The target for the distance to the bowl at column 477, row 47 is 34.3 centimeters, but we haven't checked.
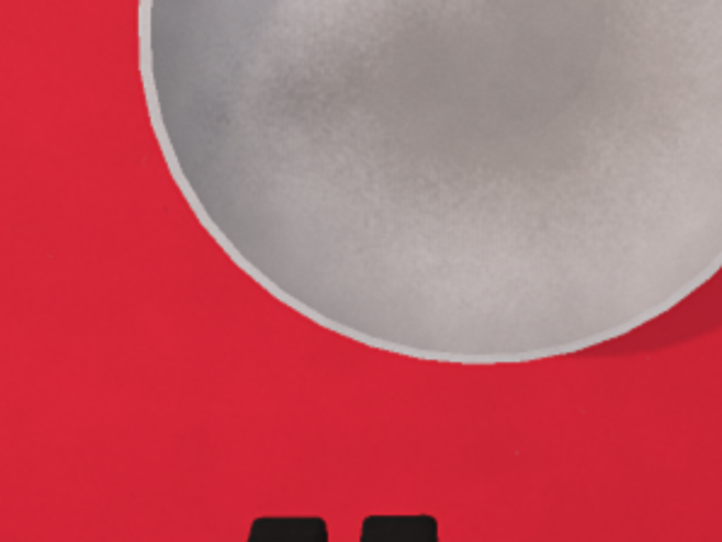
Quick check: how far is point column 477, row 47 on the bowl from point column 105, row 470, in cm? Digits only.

20.7

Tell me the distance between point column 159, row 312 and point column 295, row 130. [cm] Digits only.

8.9

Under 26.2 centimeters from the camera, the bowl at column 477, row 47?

No

